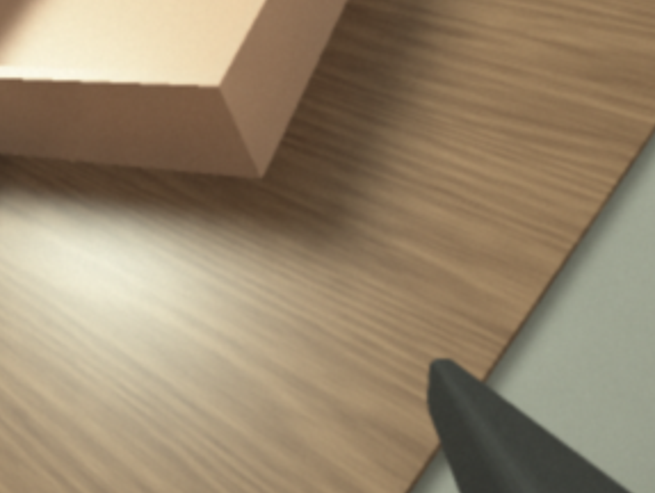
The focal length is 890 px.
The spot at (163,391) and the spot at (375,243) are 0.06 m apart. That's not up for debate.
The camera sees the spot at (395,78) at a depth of 0.25 m.
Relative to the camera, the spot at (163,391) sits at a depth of 0.2 m.
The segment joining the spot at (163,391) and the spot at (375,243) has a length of 0.06 m.
